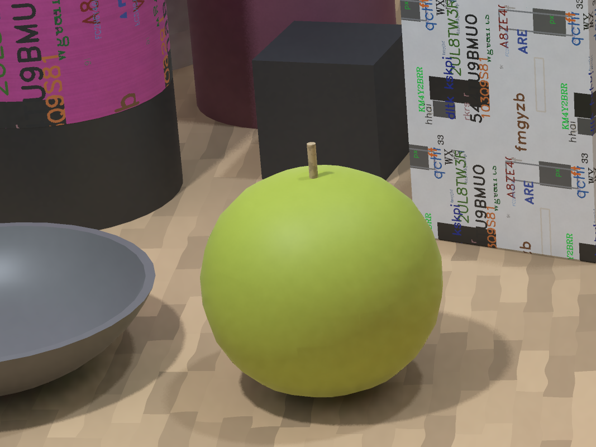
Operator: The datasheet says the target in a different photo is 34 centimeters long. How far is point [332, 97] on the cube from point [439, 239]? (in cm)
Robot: ~7.4 centimeters
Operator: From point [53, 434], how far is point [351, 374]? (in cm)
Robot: ~8.8 centimeters
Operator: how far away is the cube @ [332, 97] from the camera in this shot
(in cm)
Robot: ~87.3 centimeters
